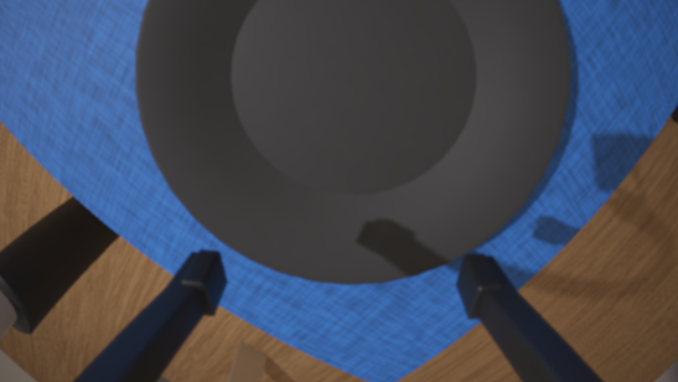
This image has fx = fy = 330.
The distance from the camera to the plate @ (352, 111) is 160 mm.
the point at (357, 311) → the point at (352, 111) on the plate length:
138 mm
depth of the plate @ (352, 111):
160 mm
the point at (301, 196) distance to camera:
176 mm
